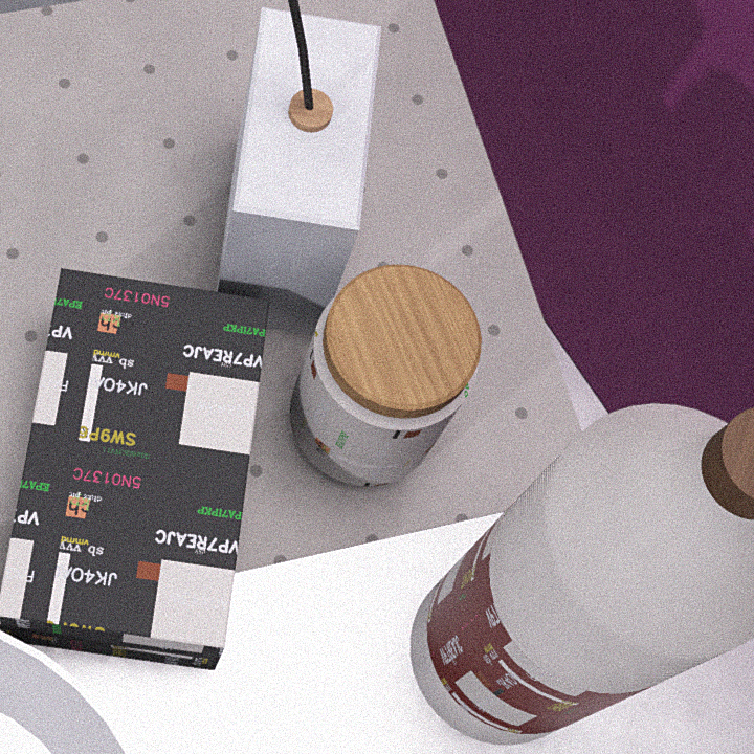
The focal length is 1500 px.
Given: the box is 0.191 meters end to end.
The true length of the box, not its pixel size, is 0.191 meters.
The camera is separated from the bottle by 0.528 meters.
